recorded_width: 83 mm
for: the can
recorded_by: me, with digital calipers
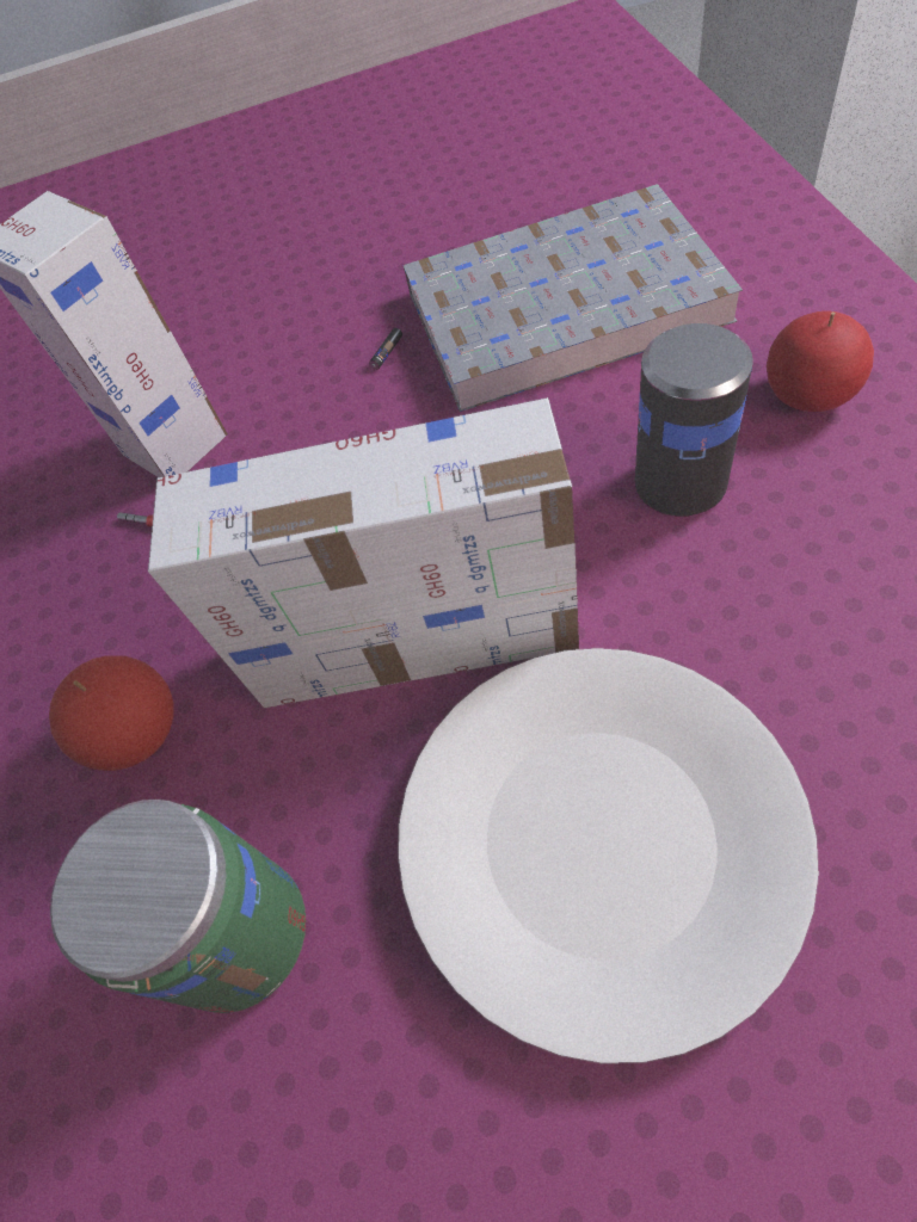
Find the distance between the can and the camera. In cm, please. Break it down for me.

Physical size = 8.3 cm, as given
Opposite edges: (639, 409), (738, 429)
Size in pixels = √((738 - 639)² + (429 - 409)²) = 101 px
Focal length ≈ 800 px
Depth = focal length × physical size / size in pixels = 800 × 8.3 / 101 = 65.7 cm
